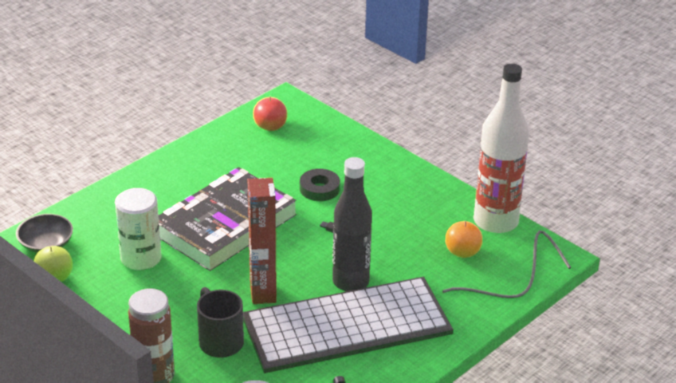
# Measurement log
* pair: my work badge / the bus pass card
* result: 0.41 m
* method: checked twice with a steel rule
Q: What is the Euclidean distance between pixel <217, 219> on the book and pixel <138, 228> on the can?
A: approx. 0.16 m
